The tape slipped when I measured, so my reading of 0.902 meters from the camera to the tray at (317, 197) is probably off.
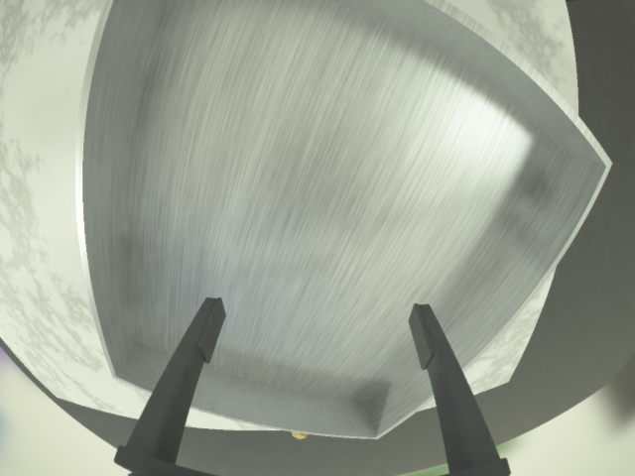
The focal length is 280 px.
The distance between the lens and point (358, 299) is 0.163 meters.
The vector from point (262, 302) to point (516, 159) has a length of 0.169 meters.
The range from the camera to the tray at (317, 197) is 0.131 meters.
